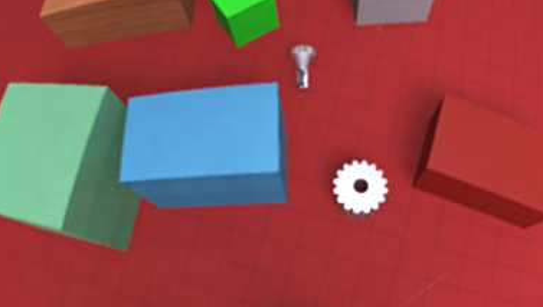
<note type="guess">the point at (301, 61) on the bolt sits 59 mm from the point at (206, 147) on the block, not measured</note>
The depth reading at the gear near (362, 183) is 157 mm.
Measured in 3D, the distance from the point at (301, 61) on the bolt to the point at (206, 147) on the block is 69 mm.
